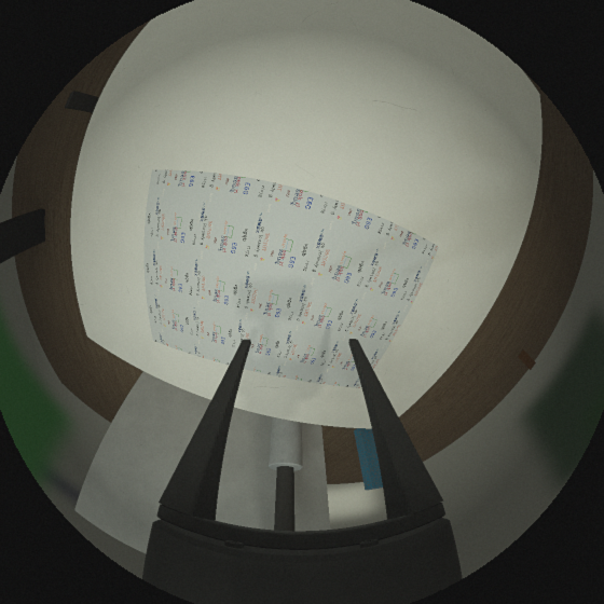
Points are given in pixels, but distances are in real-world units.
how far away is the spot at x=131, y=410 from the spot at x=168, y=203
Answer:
They're about 23.6 in apart.
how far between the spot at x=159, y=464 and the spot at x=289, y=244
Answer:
About 23.5 in apart.
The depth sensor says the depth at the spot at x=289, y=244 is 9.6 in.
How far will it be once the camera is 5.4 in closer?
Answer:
It works out to 4.2 in.
